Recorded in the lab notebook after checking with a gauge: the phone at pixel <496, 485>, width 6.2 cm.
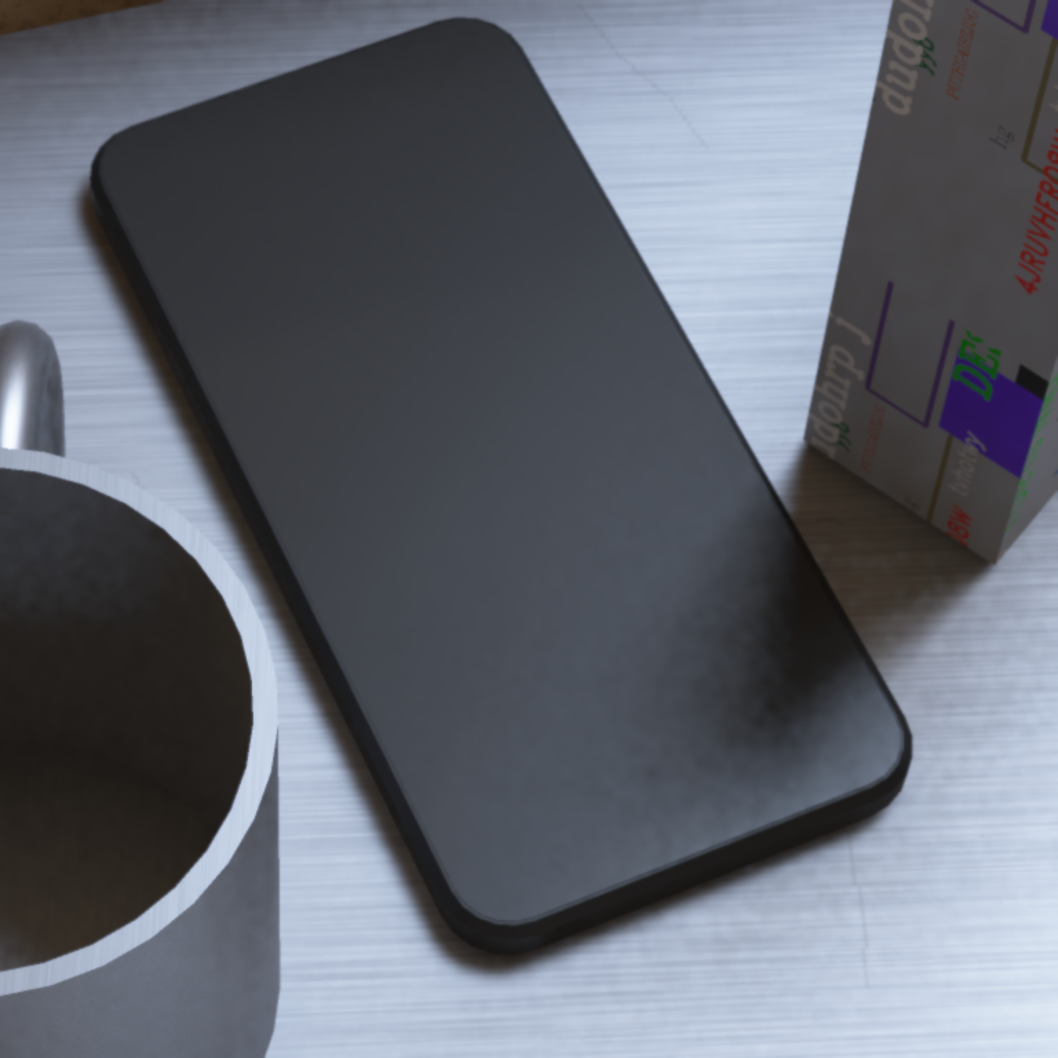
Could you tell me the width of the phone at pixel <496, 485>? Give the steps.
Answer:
Actual size ≈ 6.2 cm, as given
There's nothing to calculate: the width is 6.2 cm.
